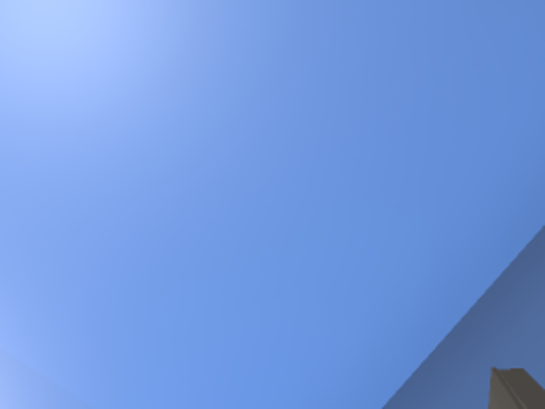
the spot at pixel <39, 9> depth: 28.4 cm
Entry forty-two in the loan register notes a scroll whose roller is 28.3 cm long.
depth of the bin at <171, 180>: 31.1 cm
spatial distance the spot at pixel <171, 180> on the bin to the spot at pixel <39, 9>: 7.1 cm
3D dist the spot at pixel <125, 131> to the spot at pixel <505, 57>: 13.7 cm
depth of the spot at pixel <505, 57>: 33.4 cm
